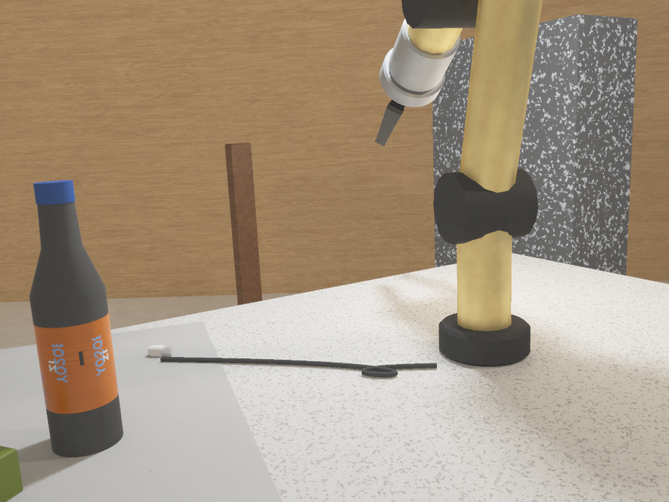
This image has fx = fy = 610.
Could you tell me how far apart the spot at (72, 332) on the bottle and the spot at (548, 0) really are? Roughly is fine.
396 cm

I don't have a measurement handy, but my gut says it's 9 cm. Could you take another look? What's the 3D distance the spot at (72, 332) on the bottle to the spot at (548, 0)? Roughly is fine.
396 cm

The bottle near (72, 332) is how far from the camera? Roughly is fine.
50 cm

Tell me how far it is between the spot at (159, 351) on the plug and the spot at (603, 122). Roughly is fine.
121 cm

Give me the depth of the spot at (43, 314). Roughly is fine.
50 cm

